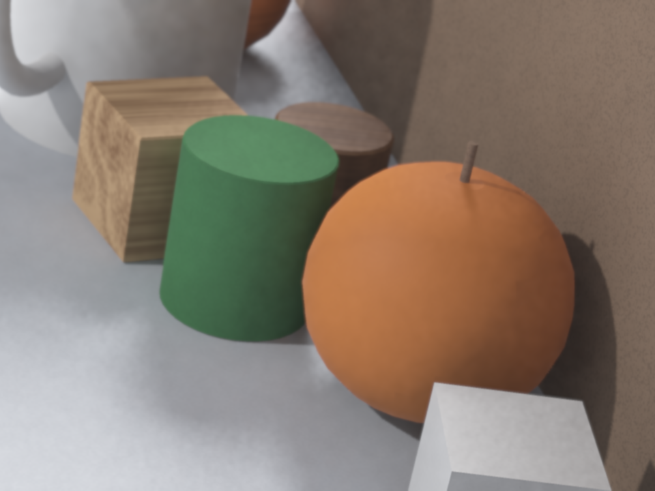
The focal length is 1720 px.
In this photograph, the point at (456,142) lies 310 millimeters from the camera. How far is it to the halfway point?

155 millimeters

